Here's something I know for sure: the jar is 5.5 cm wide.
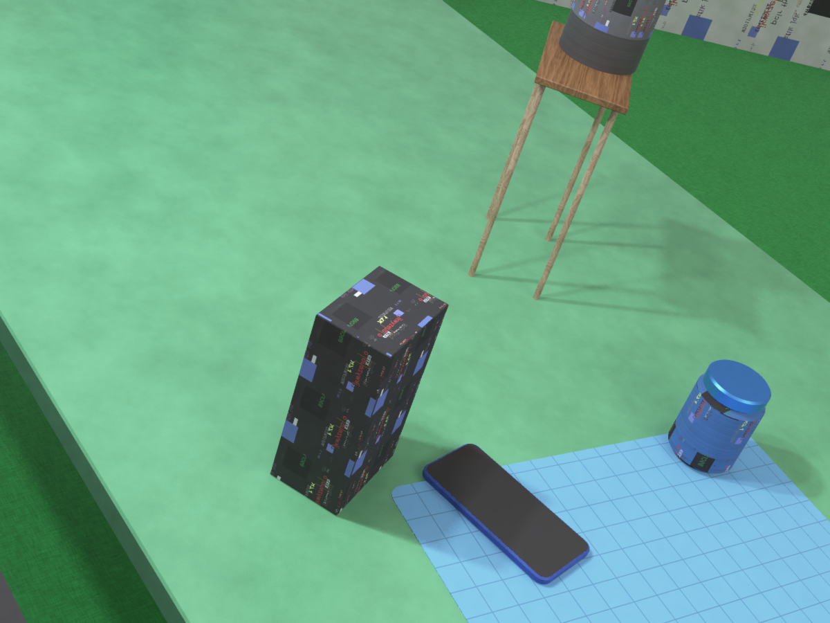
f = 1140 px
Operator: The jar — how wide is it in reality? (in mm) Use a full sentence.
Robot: The physical width of the jar comes out to 55 millimetres.
